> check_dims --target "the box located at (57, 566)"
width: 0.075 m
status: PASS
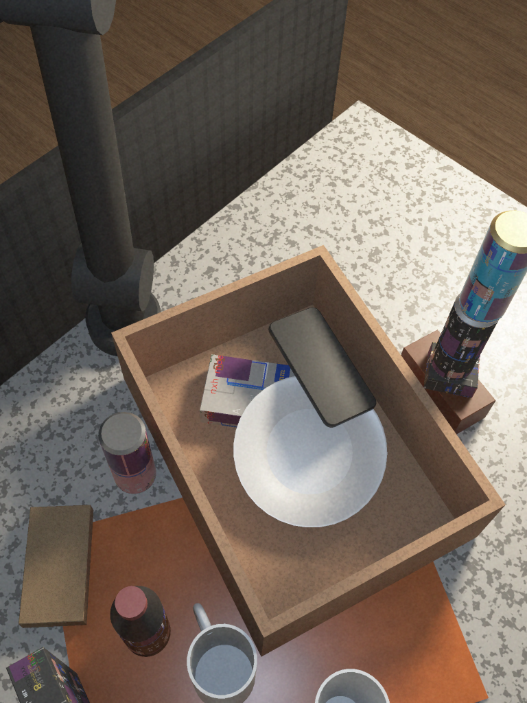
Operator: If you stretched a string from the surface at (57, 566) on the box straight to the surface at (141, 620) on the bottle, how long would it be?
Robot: about 0.18 m
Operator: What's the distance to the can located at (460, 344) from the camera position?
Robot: about 0.902 m
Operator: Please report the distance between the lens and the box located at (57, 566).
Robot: about 0.904 m
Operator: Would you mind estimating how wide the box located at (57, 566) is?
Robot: 0.075 m
